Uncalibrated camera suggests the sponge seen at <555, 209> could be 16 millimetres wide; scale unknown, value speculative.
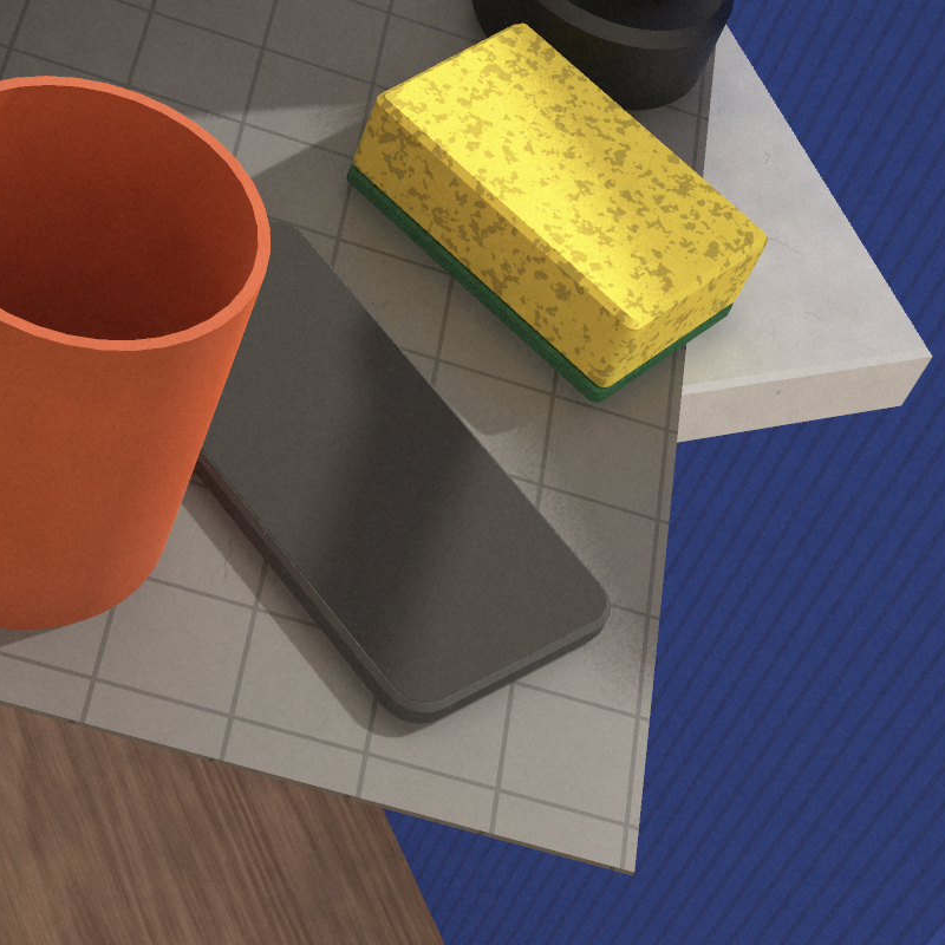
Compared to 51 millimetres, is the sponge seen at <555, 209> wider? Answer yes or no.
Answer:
Yes.
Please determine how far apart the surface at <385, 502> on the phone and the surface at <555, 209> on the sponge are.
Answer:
Around 108 millimetres.
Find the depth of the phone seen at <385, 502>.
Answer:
Around 752 millimetres.
